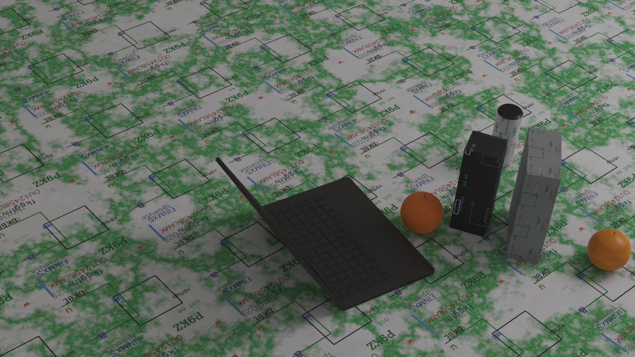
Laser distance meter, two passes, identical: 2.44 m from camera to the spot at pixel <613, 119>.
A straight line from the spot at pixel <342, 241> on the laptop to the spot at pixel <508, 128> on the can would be 0.43 m long.
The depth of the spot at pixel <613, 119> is 2.44 m.
